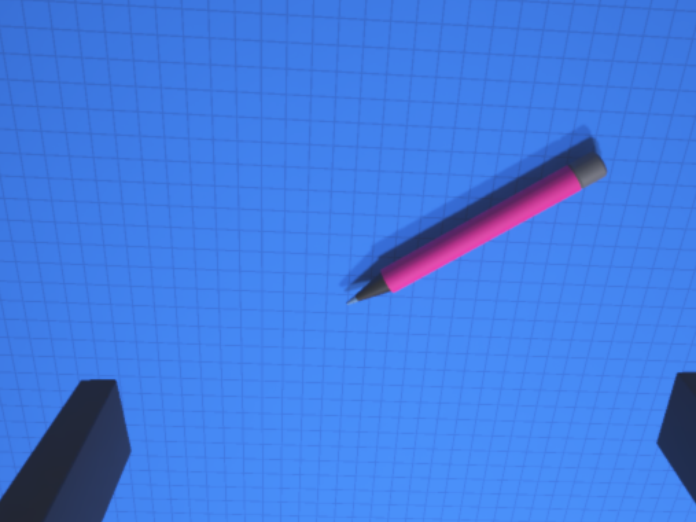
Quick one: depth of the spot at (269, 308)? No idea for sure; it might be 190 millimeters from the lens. 235 millimeters
